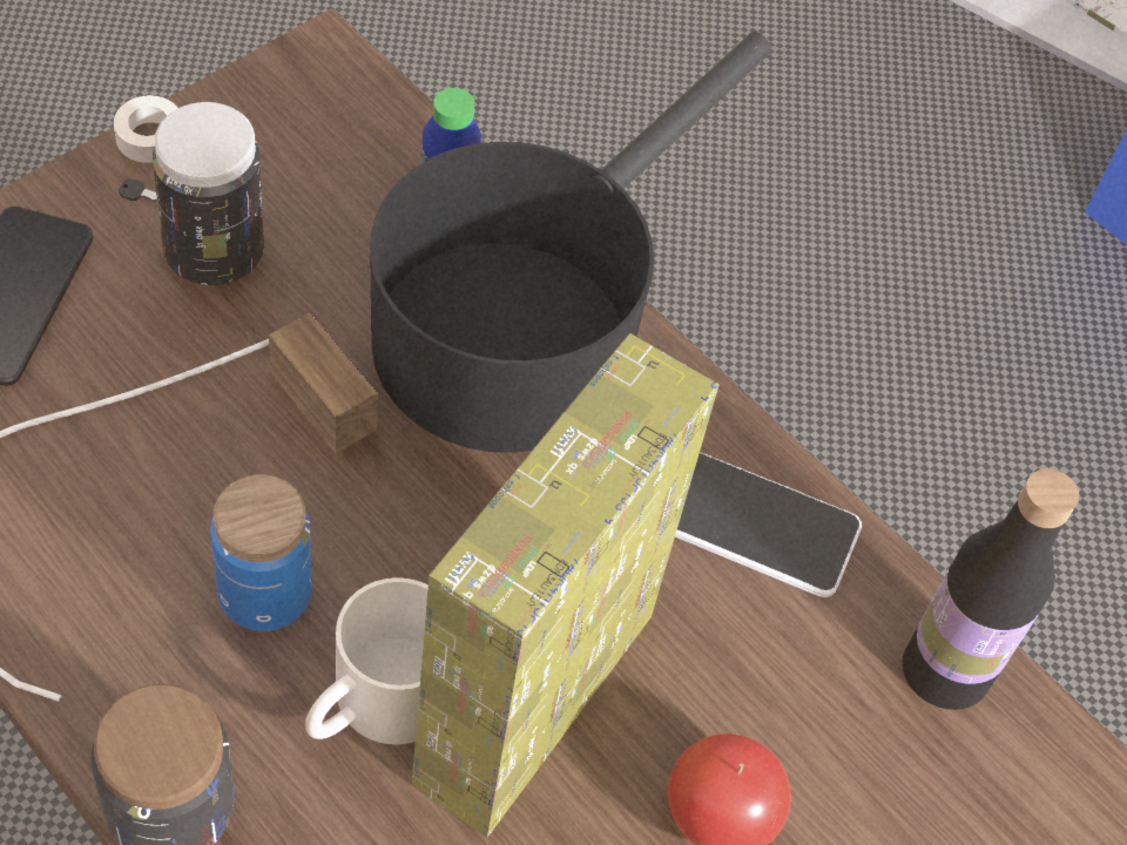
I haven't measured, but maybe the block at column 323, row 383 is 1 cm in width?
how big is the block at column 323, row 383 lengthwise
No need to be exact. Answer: 10 cm
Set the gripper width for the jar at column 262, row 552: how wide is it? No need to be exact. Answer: 6 cm
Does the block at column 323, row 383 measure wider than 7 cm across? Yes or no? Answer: no
